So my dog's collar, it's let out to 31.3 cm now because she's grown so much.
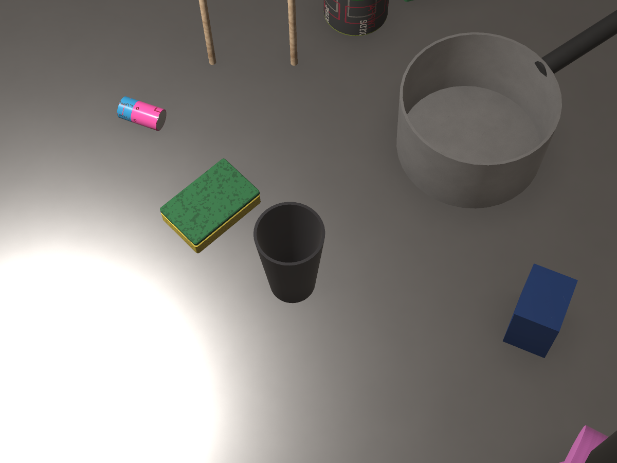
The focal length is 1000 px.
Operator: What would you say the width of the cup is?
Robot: 6.5 cm
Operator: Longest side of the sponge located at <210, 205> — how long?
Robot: 9.6 cm
